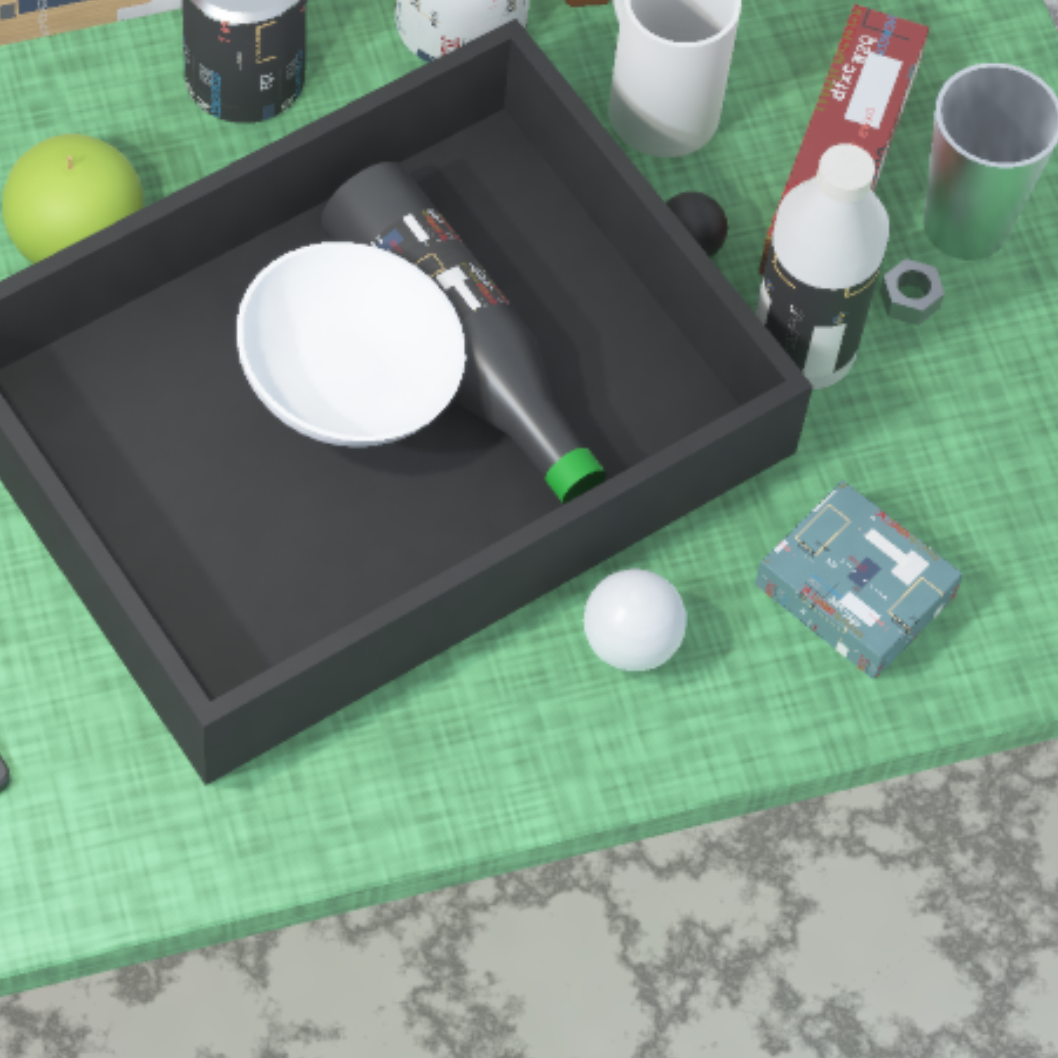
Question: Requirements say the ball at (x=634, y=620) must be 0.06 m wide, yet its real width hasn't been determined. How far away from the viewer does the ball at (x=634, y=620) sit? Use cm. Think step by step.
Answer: Real span ≈ 5.5 cm
Edge pixels: (585, 620), (686, 620)
Span in the image = 686 − 585 = 101 px
Focal length ≈ 3620 px
Distance from the camera = focal length × real span ÷ span in the image = 3620 × 5.5 ÷ 101 = 197.1 cm
